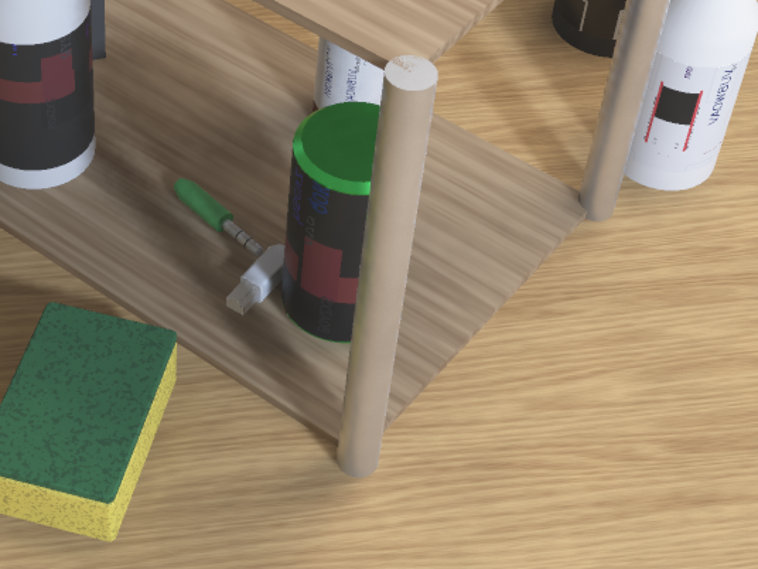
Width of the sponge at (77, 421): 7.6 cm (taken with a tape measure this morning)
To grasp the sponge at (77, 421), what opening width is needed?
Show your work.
True size = 7.6 cm (your figure)
There's nothing to calculate: the width is 7.6 cm.
